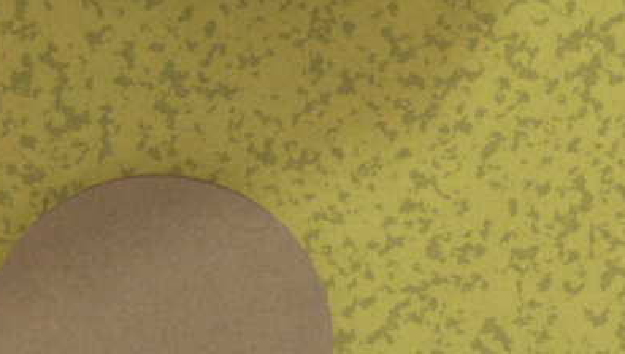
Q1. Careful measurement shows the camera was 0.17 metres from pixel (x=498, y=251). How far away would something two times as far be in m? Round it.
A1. 0.34

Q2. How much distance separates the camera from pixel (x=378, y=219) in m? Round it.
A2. 0.16

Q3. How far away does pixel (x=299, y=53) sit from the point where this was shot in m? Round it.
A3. 0.15

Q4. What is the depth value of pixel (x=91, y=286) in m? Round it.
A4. 0.16

